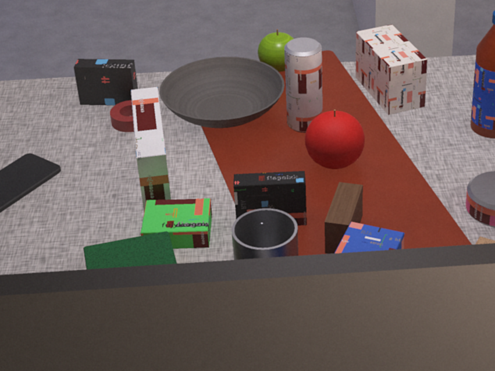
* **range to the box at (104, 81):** 1.55 metres
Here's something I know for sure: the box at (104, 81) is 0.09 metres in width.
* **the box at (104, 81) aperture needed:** 0.09 metres
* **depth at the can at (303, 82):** 1.39 metres
